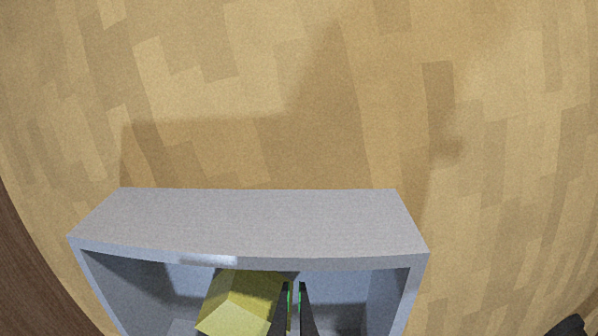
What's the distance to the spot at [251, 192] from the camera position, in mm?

about 151 millimeters

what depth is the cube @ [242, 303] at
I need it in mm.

about 135 millimeters

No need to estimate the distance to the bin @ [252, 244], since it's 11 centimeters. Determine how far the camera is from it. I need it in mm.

110 millimeters

